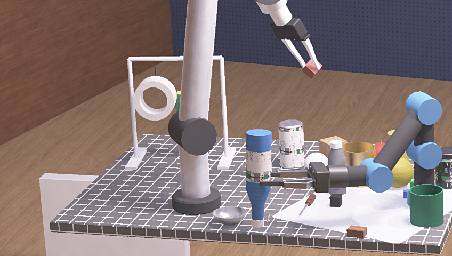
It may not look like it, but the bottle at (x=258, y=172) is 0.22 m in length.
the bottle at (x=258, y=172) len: 0.22 m
